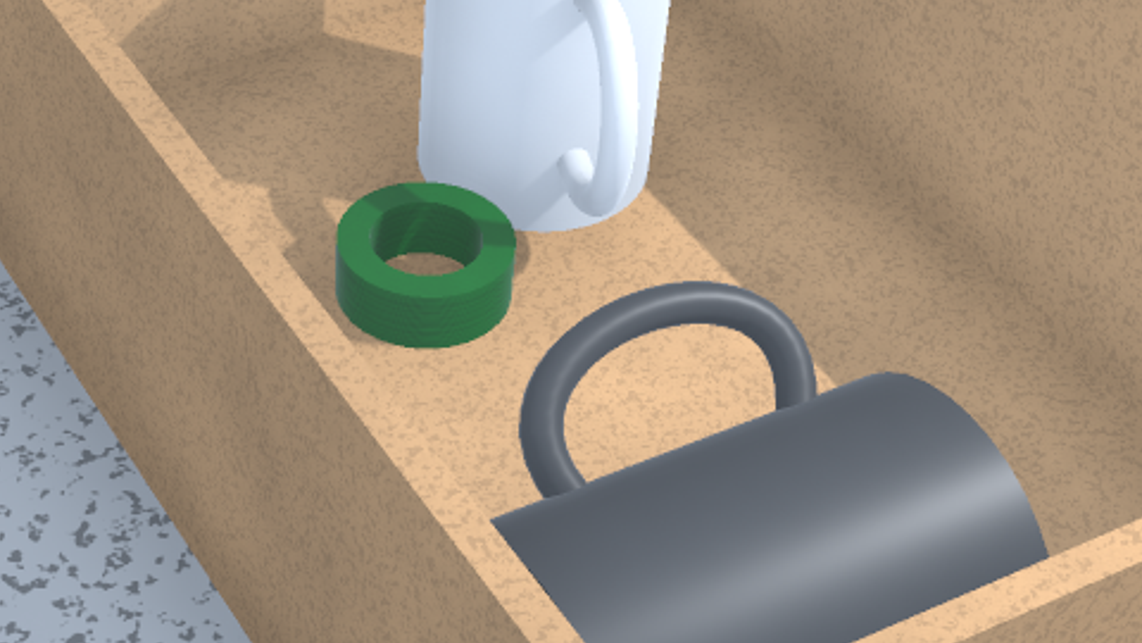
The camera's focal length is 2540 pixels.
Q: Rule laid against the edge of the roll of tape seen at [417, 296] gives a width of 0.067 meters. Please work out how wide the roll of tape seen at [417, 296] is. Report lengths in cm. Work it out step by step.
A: Real span = 6.7 cm (your figure)
There's nothing to calculate: the width is 6.7 cm.
